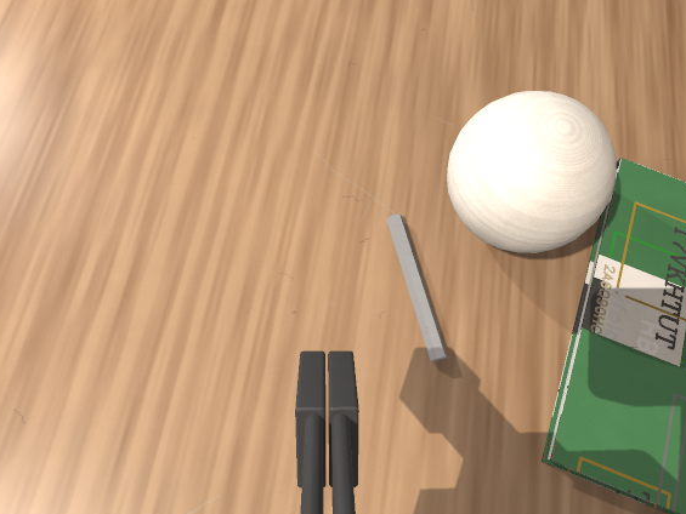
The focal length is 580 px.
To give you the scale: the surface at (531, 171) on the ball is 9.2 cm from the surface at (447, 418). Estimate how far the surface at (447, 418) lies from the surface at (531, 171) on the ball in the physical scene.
9.2 cm

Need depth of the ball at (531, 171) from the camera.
about 19.1 cm

